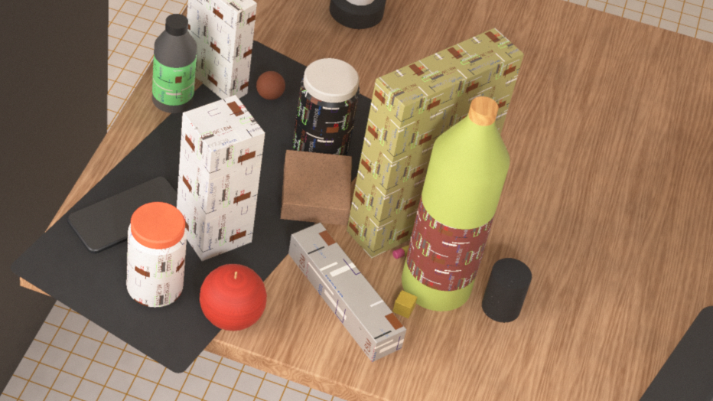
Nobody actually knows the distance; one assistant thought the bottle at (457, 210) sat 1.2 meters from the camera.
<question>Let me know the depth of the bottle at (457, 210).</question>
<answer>Estimated at 1.7 meters.</answer>
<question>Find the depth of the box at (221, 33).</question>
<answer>2 meters or so.</answer>
